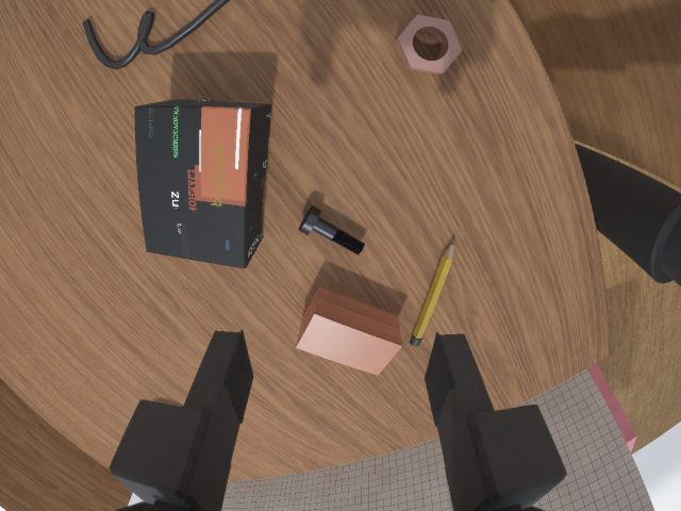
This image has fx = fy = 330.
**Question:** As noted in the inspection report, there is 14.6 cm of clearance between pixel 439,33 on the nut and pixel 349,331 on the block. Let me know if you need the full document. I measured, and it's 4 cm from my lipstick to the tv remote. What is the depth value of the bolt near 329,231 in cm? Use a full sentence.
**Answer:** Measured from the camera, the bolt near 329,231 is 15.5 centimetres away.

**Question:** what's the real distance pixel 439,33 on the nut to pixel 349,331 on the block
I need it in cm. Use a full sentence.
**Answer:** The straight-line distance between pixel 439,33 on the nut and pixel 349,331 on the block is 14.6 centimetres.

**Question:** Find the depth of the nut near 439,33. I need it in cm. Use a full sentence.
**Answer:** In camera coordinates, the nut near 439,33 has a depth of 10.9 centimetres.

